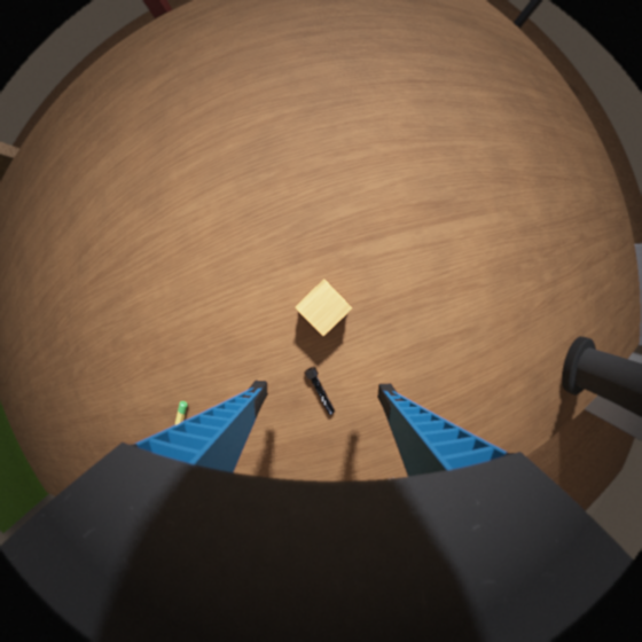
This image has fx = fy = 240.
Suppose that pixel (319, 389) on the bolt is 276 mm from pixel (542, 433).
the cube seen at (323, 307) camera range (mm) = 143
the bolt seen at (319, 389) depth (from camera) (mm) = 167
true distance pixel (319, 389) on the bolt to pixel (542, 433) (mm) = 276
